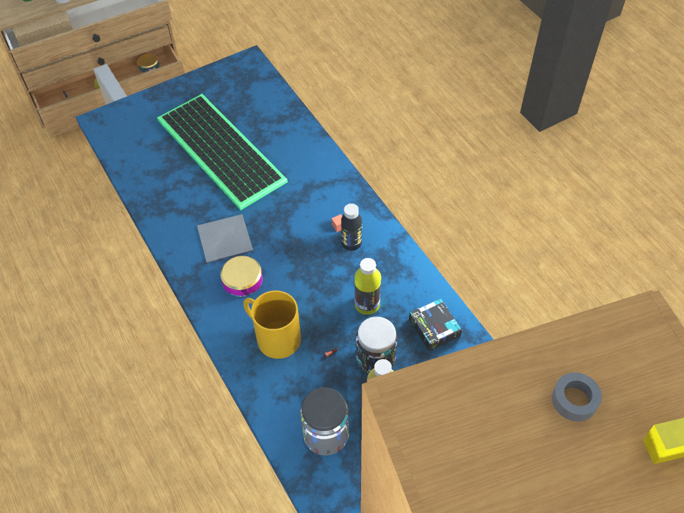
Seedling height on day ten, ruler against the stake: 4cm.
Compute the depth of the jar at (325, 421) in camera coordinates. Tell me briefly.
The z-distance from the camera to the jar at (325, 421) is 137cm.
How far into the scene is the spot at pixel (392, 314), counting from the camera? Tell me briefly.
The depth of the spot at pixel (392, 314) is 163cm.
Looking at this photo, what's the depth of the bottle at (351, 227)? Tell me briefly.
The z-distance from the camera to the bottle at (351, 227) is 166cm.
